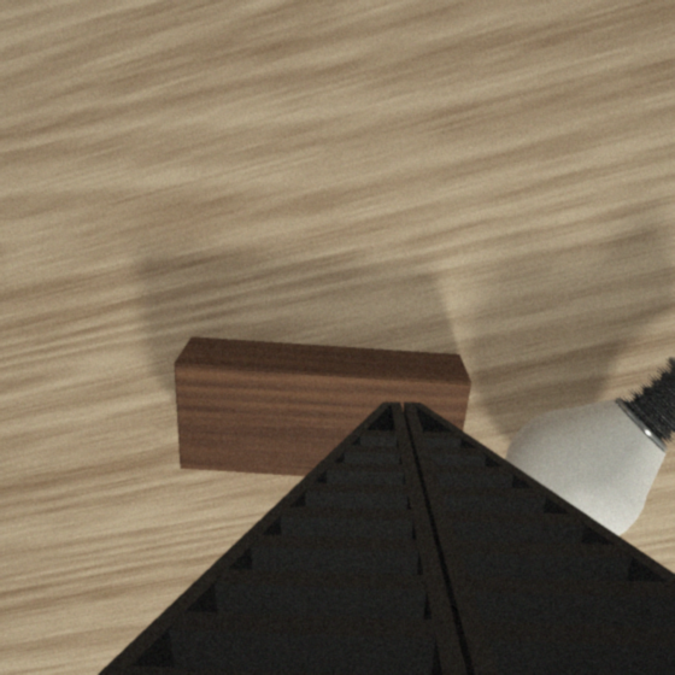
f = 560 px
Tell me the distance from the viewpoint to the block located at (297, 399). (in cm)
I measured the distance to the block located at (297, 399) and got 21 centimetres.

21 centimeters

